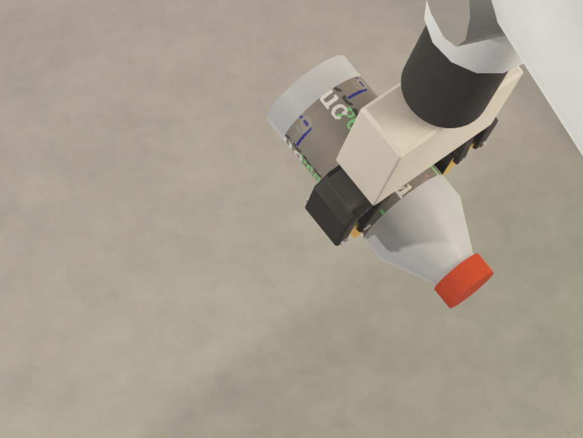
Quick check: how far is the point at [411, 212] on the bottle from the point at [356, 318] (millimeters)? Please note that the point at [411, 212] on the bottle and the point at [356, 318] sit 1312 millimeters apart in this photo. Going straight from the point at [411, 212] on the bottle to the point at [356, 318] covers 1312 millimeters.
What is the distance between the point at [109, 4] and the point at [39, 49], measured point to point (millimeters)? The straight-line distance between the point at [109, 4] and the point at [39, 49] is 117 millimeters.
